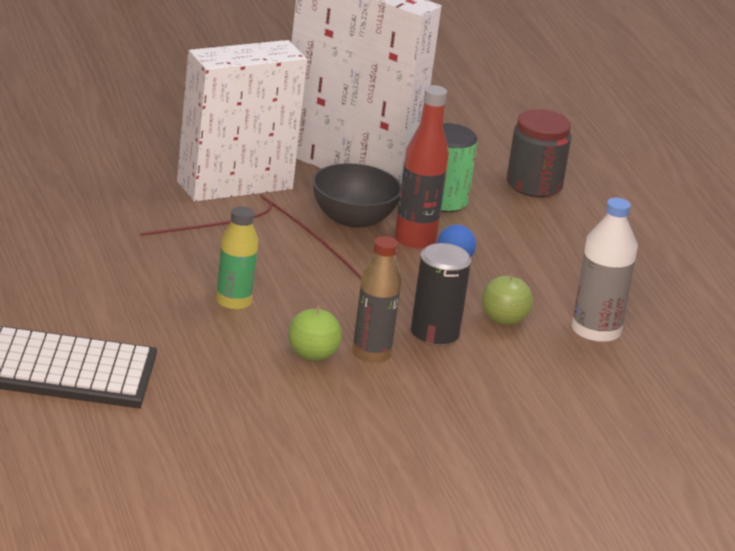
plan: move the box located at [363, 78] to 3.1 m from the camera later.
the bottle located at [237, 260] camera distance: 3.5 m
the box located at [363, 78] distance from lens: 3.8 m
